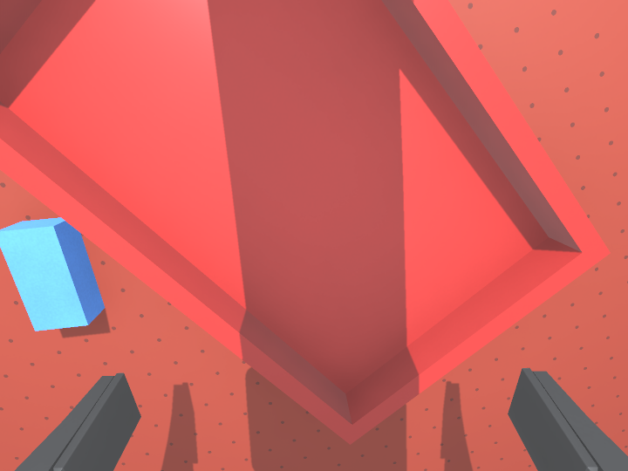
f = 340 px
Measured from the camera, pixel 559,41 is 4.3 in away.
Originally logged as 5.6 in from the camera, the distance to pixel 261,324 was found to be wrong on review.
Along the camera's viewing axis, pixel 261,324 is 5.2 in out.
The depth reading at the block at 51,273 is 4.4 in.
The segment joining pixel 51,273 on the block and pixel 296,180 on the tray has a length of 3.3 in.
